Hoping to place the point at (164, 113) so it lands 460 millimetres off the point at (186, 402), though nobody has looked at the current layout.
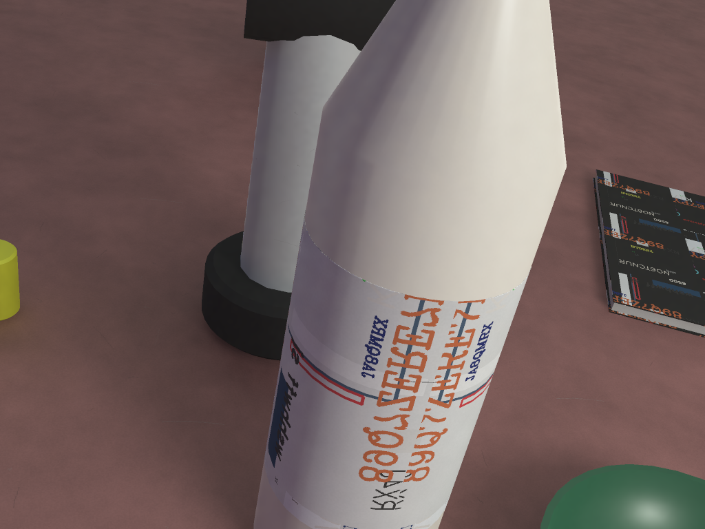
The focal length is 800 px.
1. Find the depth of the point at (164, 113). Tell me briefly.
Along the camera's viewing axis, the point at (164, 113) is 670 millimetres out.
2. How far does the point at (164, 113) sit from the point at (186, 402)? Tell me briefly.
Measured in 3D, the distance from the point at (186, 402) to the point at (164, 113) is 350 millimetres.
